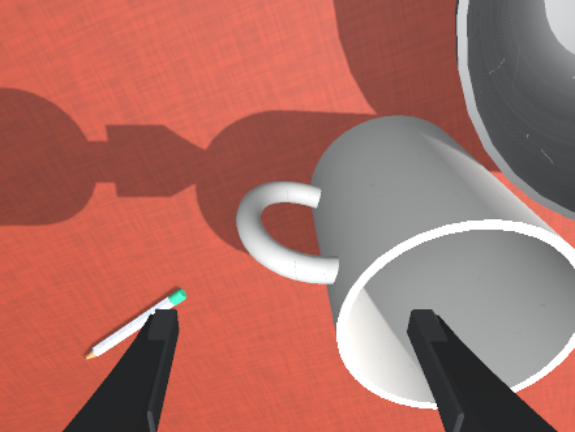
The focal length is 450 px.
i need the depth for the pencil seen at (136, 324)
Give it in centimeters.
26.8
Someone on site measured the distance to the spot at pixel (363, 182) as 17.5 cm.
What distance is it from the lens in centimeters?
17.5
